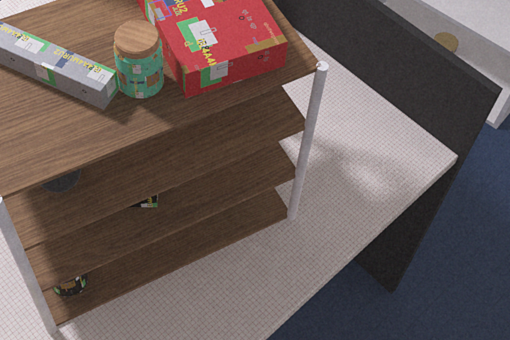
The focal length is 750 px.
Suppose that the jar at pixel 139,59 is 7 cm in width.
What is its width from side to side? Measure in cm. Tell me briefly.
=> 7 cm
